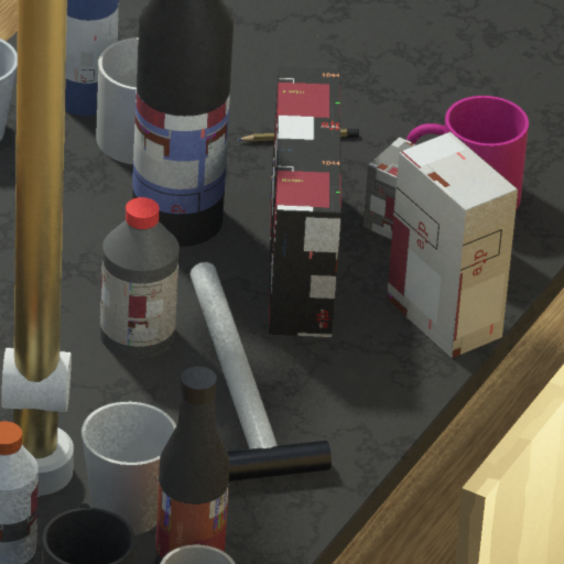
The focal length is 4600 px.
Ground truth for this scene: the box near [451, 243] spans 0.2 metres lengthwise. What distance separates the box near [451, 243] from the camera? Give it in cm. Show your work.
True size = 20.0 cm (your figure)
Edges: (442, 350), (460, 141)
Apparent size = √((460 − 442)² + (350 − 141)²) = 210 px
Depth = focal length × true size / apparent size = 4600 × 20.0 / 210 = 438.1 cm
